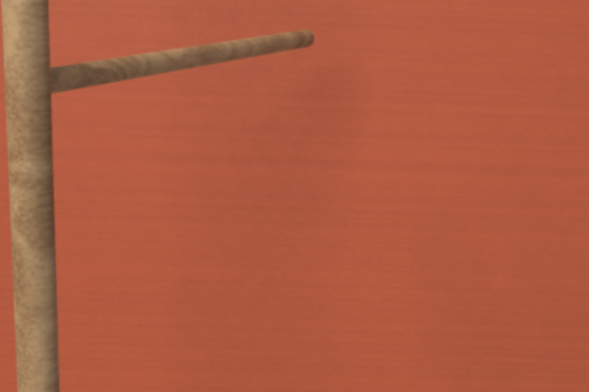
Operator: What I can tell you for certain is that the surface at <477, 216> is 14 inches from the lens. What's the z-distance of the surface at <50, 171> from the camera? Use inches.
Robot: Approx. 8 inches
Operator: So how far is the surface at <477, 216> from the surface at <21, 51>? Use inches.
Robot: Approx. 8 inches
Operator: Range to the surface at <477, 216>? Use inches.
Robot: 14 inches
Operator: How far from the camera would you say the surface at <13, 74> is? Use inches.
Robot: Approx. 7 inches
